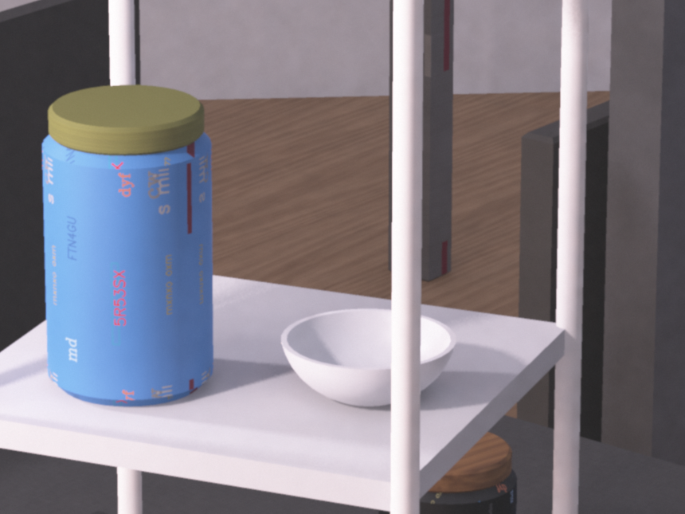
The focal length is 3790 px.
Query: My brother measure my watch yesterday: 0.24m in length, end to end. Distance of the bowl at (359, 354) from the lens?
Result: ~1.98m
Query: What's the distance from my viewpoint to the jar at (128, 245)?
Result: ~1.91m
